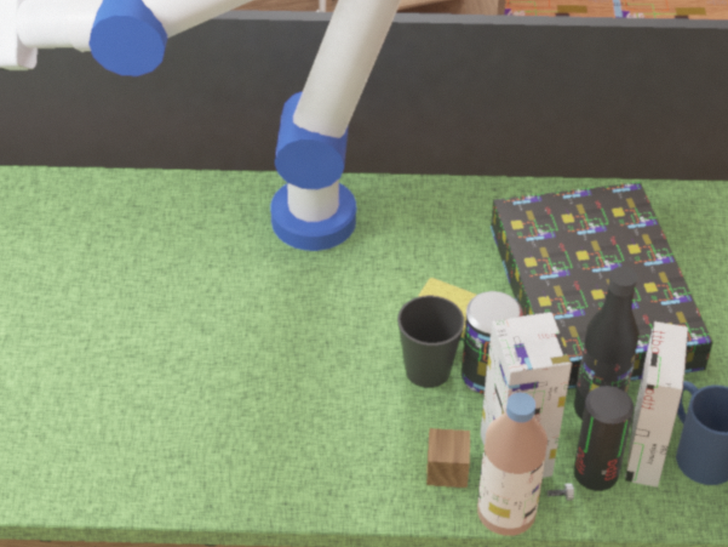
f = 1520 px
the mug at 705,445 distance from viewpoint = 1.73 meters
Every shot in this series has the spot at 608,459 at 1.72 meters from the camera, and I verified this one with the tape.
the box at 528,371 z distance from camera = 1.63 meters
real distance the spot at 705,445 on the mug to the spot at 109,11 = 0.83 meters
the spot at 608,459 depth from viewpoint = 1.72 meters
